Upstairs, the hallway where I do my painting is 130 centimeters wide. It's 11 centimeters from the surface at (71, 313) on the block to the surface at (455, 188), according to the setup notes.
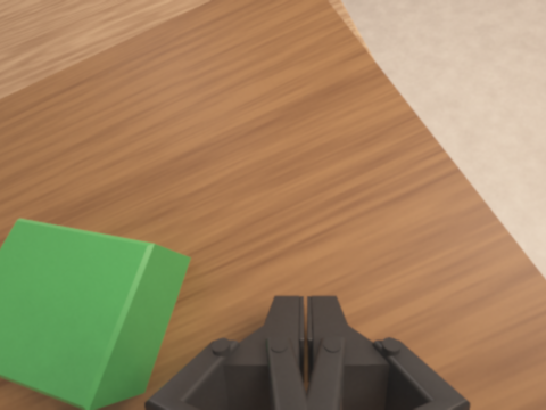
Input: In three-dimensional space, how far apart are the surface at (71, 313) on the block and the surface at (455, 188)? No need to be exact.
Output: It's 11 centimeters.
